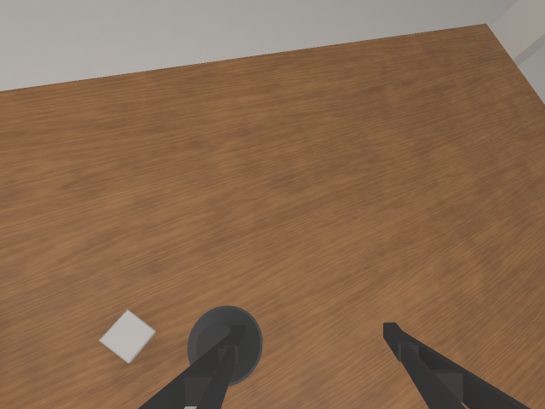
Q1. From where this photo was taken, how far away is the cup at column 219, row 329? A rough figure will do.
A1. The cup at column 219, row 329 has a depth from the camera of 45 cm.

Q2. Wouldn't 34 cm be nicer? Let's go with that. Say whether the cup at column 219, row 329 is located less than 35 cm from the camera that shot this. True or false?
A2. false

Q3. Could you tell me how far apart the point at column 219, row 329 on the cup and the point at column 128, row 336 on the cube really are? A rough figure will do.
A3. Straight-line distance, the point at column 219, row 329 on the cup to the point at column 128, row 336 on the cube: 11 cm.

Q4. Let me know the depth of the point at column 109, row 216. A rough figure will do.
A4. Seen from the camera, the point at column 109, row 216 lies at a depth of 47 cm.

